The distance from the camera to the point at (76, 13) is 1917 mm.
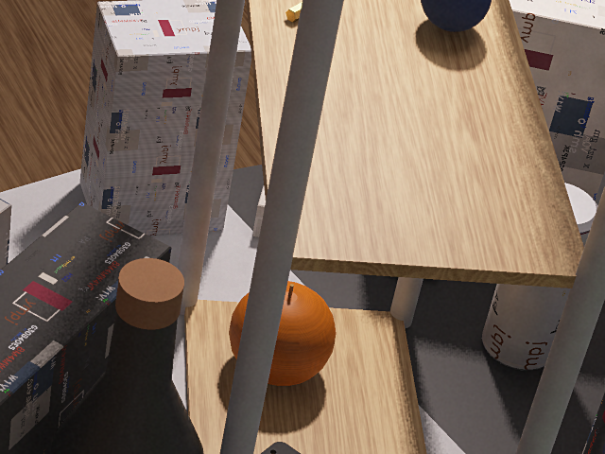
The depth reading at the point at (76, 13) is 1917 mm.
